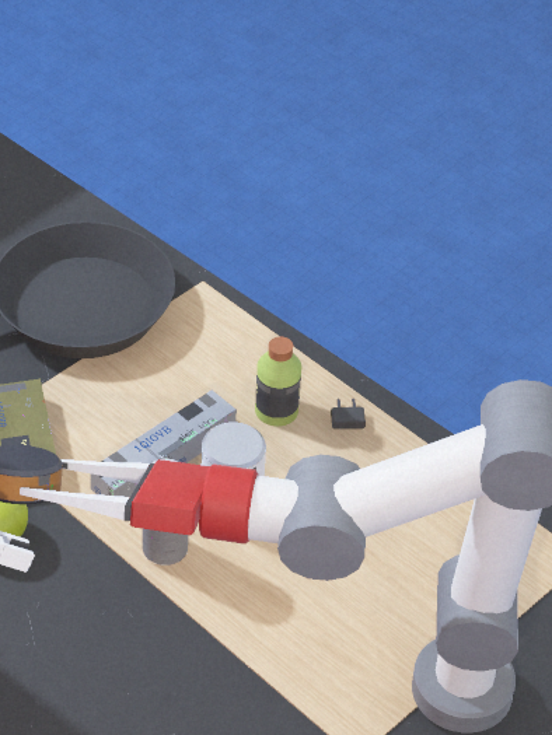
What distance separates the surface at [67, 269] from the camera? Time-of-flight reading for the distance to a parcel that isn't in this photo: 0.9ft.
~8.2ft
